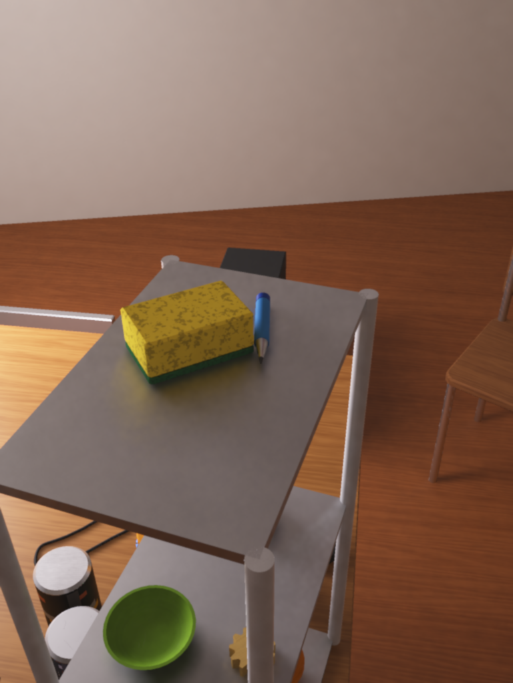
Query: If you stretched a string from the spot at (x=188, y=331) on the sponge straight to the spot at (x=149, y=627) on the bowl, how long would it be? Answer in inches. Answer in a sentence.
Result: The straight-line distance between the spot at (x=188, y=331) on the sponge and the spot at (x=149, y=627) on the bowl is 12.2in.
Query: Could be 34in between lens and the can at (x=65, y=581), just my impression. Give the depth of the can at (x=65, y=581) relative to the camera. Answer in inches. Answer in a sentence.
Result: The depth of the can at (x=65, y=581) is 35in.
